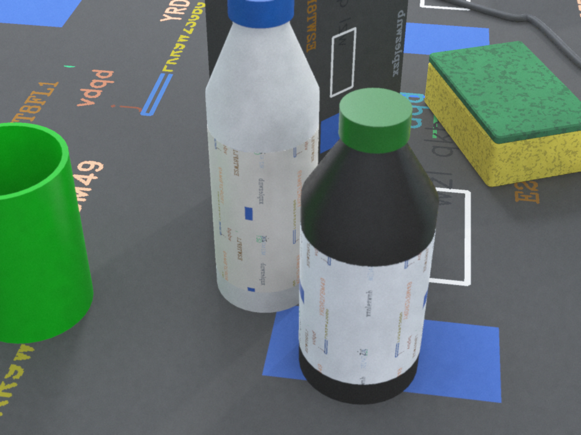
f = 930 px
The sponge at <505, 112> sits 58.8 centimetres from the camera.
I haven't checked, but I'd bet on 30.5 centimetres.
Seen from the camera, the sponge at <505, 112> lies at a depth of 58.8 centimetres.
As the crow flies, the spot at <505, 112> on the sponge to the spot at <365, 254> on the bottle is 23.5 centimetres.
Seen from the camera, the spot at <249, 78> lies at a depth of 42.2 centimetres.
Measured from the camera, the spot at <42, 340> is 48.7 centimetres away.
